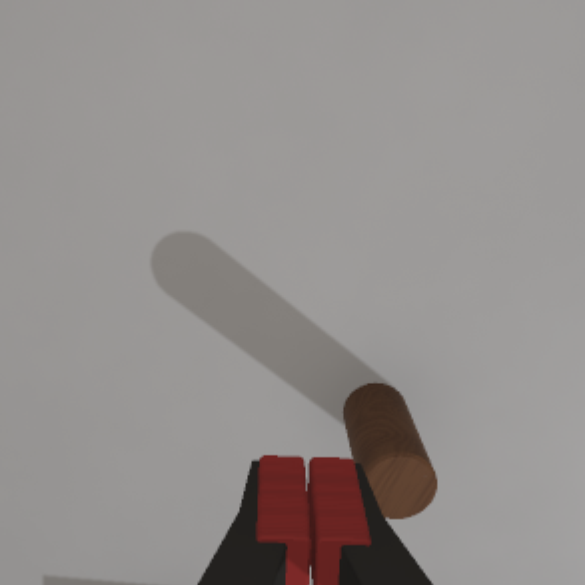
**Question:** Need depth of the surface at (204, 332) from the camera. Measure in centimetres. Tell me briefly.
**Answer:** 28 cm from the camera.

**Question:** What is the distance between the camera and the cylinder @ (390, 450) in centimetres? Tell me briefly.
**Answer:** Its depth is about 23 cm.

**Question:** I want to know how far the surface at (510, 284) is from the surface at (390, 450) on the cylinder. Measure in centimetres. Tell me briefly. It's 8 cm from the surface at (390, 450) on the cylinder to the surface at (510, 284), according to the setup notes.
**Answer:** Straight line: 8 cm.

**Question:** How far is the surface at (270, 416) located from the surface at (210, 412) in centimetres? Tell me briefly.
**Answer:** 2 cm

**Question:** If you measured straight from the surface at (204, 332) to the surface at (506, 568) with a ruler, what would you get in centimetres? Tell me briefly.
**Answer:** It comes to 16 cm.

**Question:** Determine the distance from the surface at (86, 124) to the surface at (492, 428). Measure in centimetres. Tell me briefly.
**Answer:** 19 cm

